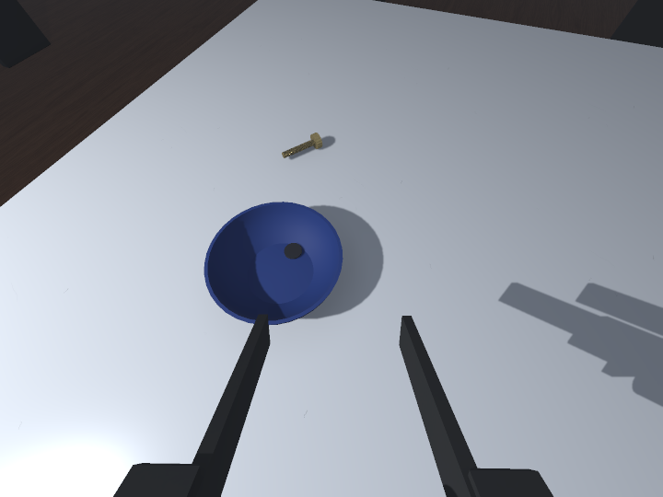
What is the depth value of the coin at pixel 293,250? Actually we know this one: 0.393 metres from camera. 0.393 metres
